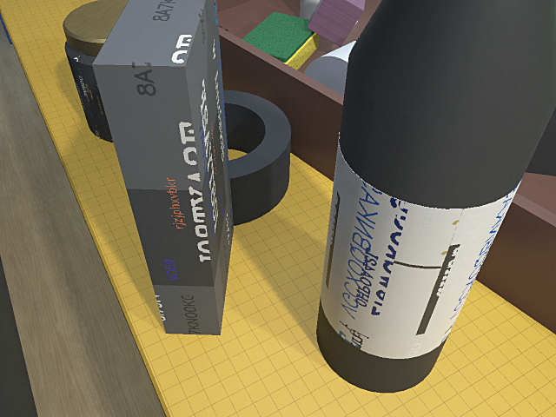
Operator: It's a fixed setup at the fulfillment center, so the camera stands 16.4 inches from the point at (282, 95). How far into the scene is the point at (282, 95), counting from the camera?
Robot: The stated value is 16.4 inches.
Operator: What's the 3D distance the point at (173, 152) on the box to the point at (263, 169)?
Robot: Straight line: 5.9 inches.
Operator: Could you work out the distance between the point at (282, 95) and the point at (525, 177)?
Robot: It comes to 8.4 inches.
